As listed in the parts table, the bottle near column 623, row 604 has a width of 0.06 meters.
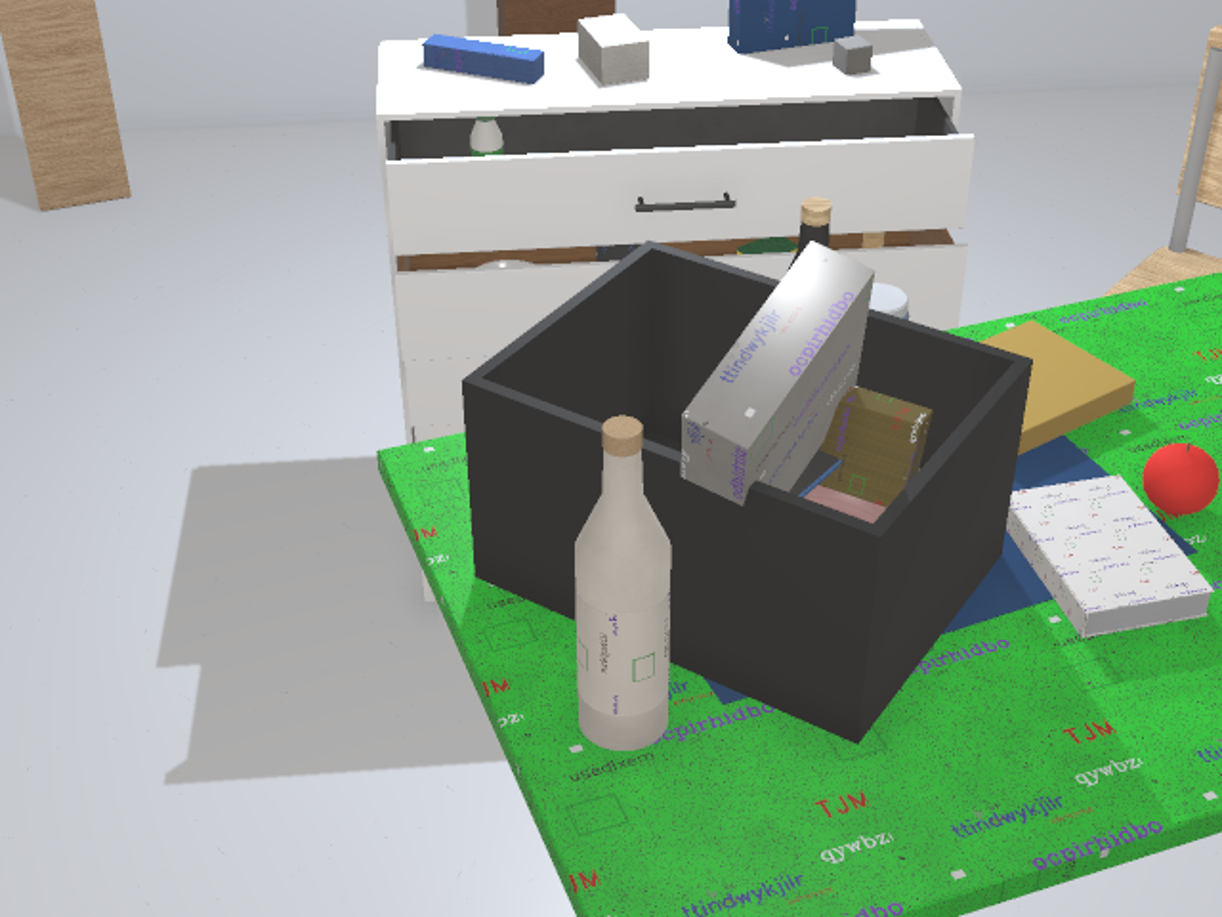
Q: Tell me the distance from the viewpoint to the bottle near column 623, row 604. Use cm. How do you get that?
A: Actual size ≈ 6.0 cm (as stated)
Edges: (575, 583), (669, 583)
Size in pixels = 669 − 575 = 94 px
Focal length ≈ 1720 px
Depth = focal length × actual size ÷ size in pixels = 1720 × 6.0 ÷ 94 = 109.8 cm
